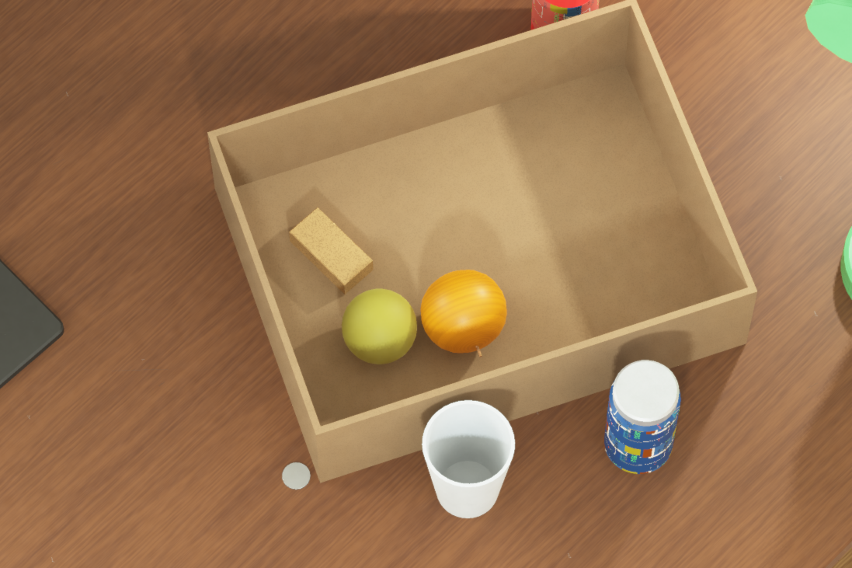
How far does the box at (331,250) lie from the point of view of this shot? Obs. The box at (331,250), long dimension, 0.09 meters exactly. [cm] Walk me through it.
Actual span = 9.0 cm (given)
Edge pixels: (301, 221), (361, 280)
Span in the image = √((361 - 301)² + (280 - 221)²) = 84 px
Focal length ≈ 3640 px
Distance from the camera = focal length × actual span / span in the image = 3640 × 9.0 / 84 = 390.0 cm
